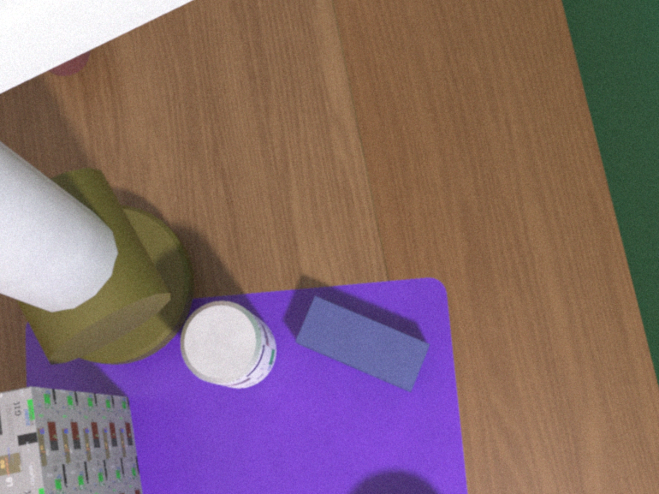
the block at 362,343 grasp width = 4.4 centimeters
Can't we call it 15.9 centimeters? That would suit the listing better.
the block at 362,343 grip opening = 4.4 centimeters
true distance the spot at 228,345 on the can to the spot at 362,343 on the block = 13.6 centimeters
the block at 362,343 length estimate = 10.8 centimeters
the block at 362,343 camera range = 102.8 centimeters
